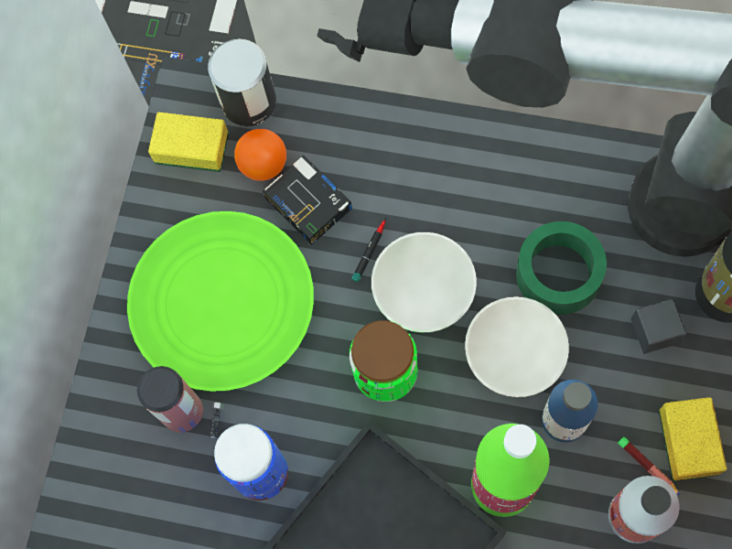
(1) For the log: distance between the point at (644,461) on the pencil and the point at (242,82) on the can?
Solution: Approx. 0.67 m
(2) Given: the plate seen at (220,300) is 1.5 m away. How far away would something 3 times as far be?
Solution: 4.5 m
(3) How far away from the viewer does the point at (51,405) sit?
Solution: Approx. 1.63 m
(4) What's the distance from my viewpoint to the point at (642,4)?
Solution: Approx. 1.8 m
